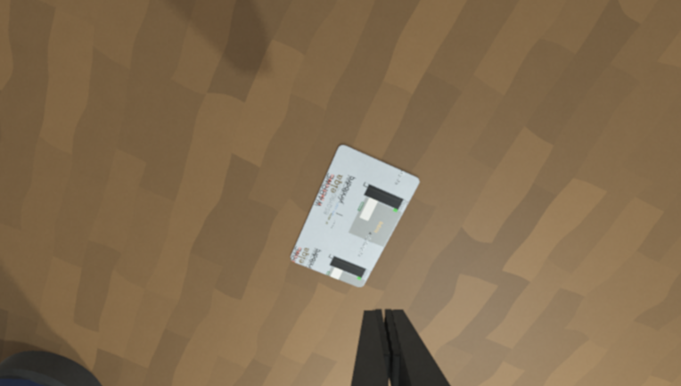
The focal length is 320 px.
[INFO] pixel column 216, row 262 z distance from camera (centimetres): 22.1
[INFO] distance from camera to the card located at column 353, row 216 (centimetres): 20.7
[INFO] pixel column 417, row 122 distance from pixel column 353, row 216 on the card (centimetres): 6.9
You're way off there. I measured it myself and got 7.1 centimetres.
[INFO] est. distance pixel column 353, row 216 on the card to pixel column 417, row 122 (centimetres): 7.1
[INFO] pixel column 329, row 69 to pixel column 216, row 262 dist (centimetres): 15
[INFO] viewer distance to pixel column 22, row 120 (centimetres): 20
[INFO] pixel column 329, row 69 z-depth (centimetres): 18.6
